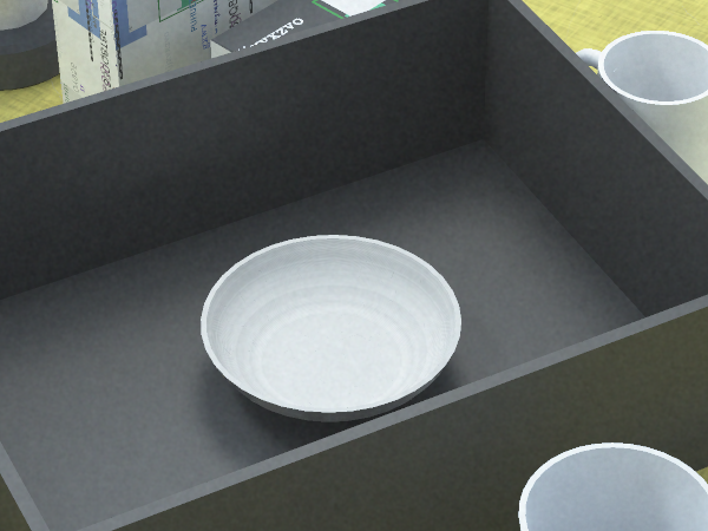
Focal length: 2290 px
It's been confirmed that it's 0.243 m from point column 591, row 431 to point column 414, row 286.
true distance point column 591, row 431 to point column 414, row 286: 0.243 m
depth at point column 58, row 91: 2.009 m
